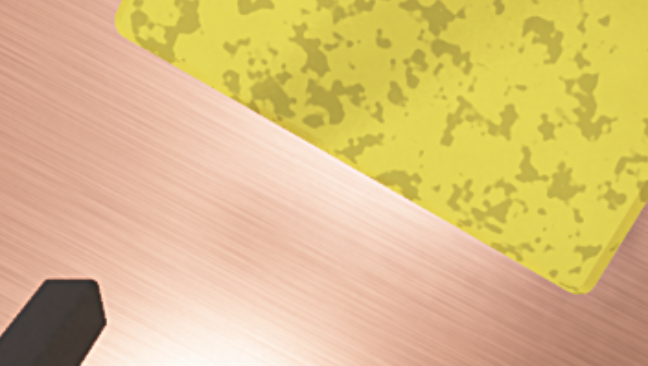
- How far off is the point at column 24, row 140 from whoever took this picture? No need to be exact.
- 20 centimeters
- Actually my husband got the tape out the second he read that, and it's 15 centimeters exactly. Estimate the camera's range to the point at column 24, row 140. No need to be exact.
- 15 centimeters
